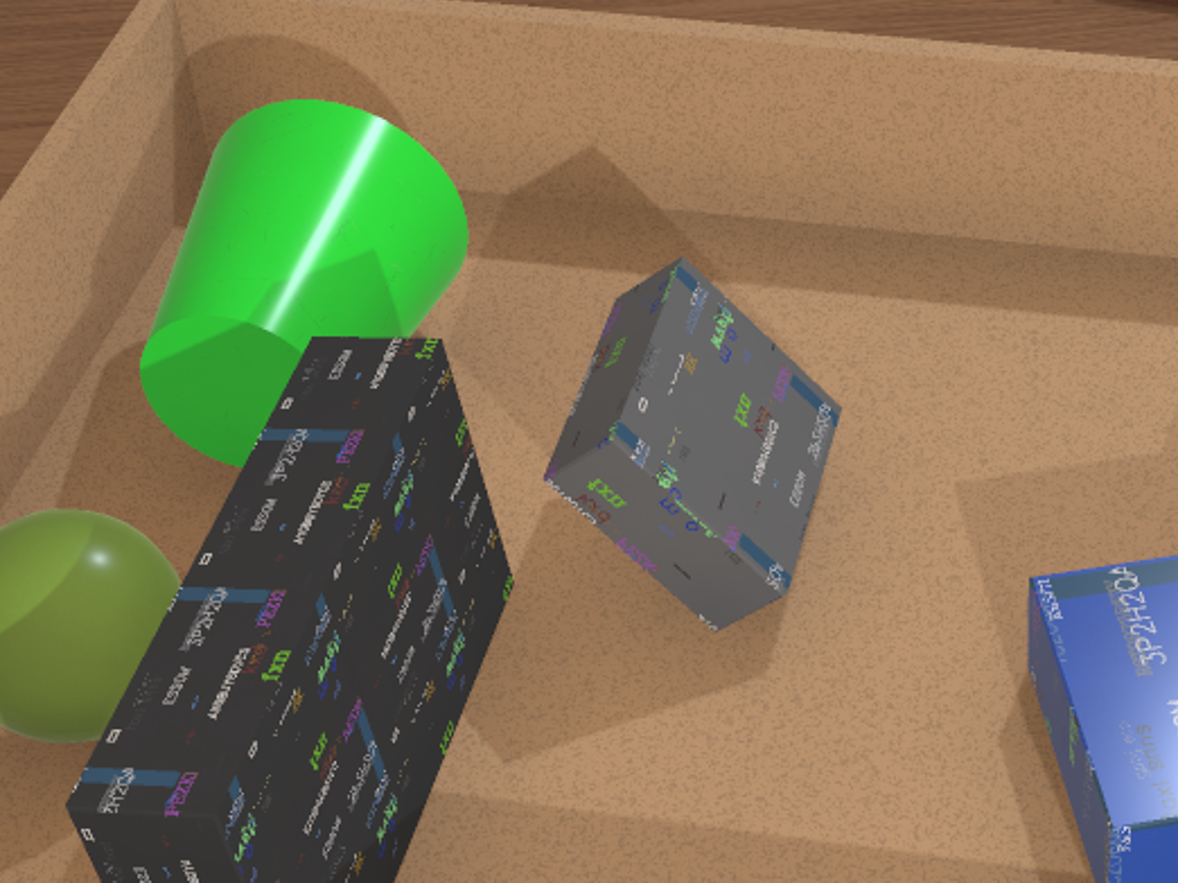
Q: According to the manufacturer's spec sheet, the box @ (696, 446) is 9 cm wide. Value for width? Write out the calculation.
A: Actual size = 9.0 cm (your figure)
Answer: 9.0 cm
